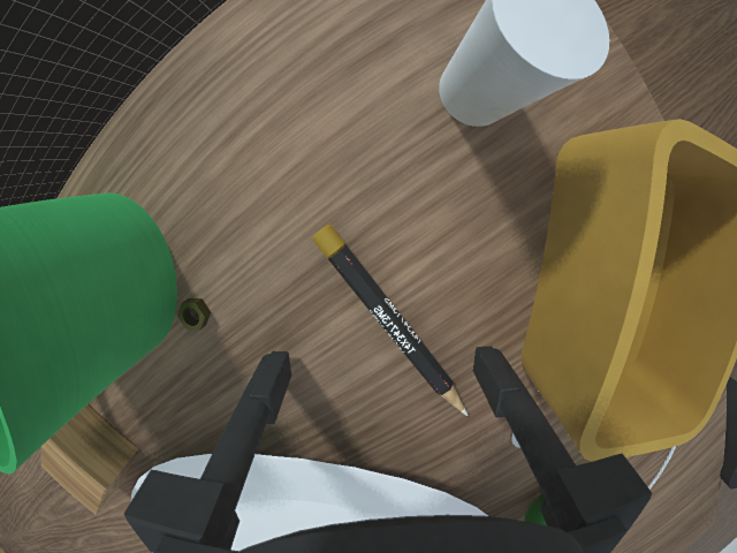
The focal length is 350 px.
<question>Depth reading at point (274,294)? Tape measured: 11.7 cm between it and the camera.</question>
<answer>11.7 cm</answer>
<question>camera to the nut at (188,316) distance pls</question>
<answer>About 11.8 cm</answer>
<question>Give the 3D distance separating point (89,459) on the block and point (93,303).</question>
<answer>About 10.8 cm</answer>
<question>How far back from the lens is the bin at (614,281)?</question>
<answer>About 7 cm</answer>
